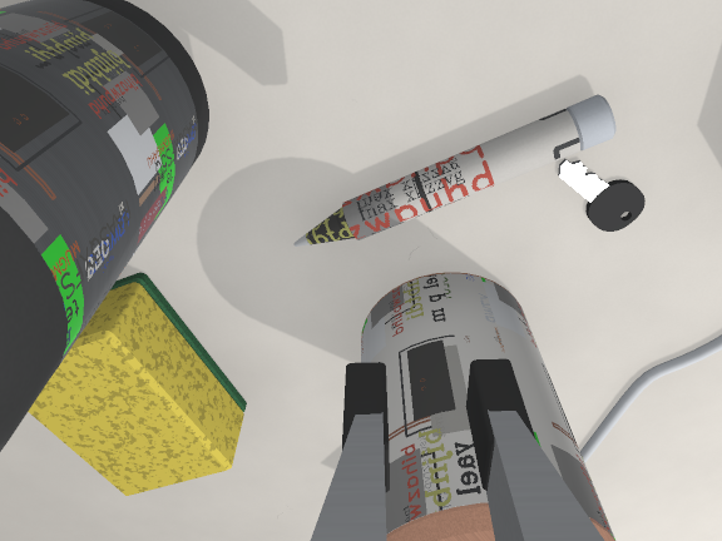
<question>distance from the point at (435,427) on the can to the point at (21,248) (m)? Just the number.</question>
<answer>0.113</answer>
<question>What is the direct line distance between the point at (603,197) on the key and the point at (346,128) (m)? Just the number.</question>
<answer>0.099</answer>
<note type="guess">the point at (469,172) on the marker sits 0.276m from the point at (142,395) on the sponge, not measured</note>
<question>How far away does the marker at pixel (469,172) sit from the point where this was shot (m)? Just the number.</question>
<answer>0.175</answer>
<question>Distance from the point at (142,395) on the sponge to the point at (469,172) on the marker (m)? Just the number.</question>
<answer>0.149</answer>
